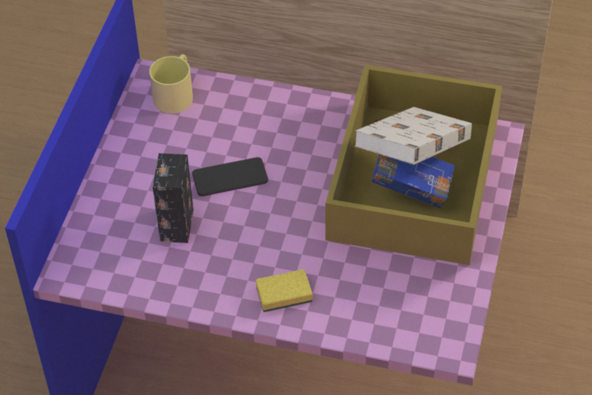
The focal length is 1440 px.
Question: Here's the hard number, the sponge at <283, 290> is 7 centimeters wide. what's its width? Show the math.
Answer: Real size = 7.0 cm (as stated)
No estimate is needed, so the answer is 7.0 cm.
